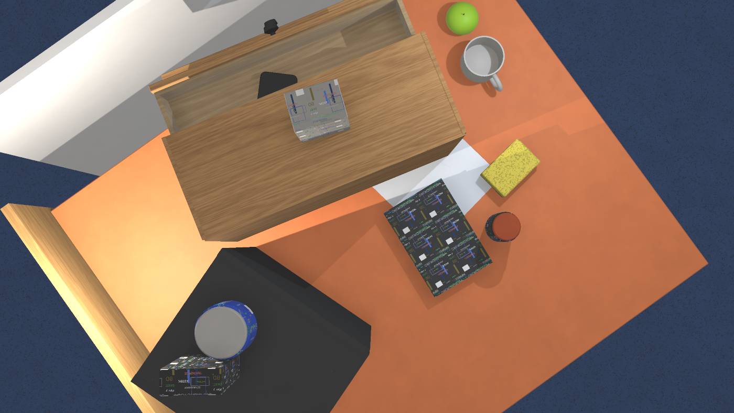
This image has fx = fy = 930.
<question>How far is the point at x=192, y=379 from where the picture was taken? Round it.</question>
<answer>Around 1.4m</answer>
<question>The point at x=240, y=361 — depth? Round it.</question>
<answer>Around 1.6m</answer>
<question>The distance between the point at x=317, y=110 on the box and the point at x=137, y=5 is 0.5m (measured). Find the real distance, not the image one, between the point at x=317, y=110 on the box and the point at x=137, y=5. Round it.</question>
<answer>0.5m</answer>
